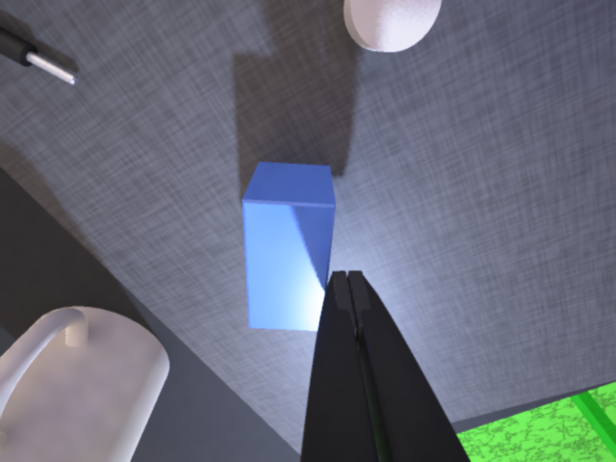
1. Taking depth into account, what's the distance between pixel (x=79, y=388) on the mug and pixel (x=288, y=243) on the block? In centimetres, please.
13.7 cm
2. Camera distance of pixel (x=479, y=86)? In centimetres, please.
13.5 cm
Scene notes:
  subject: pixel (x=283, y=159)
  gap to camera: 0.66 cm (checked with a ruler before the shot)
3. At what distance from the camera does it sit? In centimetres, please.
Roughly 15.2 cm. The 0.66 cm figure must have the wrong number or unit.
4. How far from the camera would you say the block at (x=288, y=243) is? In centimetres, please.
12.3 cm
